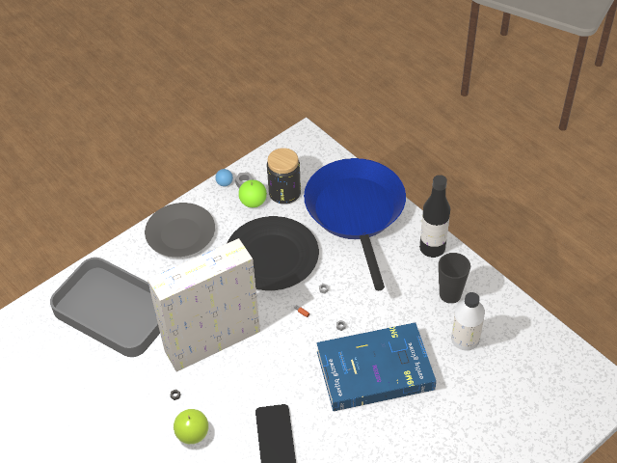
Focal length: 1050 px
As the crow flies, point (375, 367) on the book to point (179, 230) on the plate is 0.6 m.
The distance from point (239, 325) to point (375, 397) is 0.32 m.
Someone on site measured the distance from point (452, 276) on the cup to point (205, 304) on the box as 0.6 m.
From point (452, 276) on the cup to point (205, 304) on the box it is 0.6 m.
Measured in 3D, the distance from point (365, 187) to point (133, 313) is 0.67 m.
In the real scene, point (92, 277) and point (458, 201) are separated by 1.62 m, point to point.
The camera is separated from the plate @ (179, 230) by 2.6 m.
